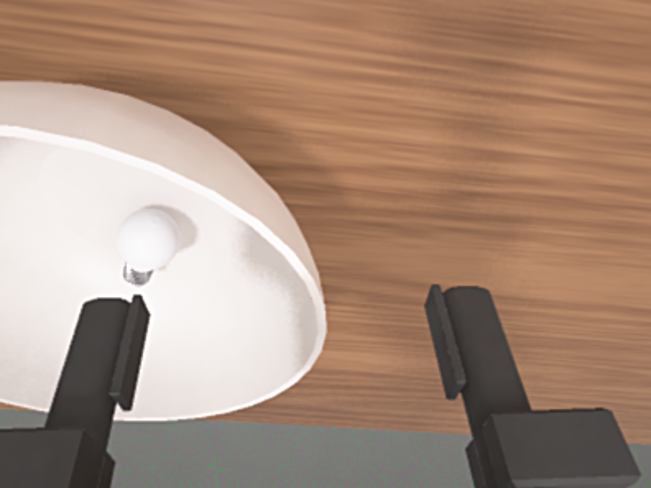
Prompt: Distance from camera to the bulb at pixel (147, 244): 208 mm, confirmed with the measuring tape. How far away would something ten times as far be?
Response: 2080 mm

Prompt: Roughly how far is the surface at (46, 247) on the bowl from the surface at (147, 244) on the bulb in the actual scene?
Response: 72 mm

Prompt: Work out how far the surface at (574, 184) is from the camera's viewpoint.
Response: 230 mm

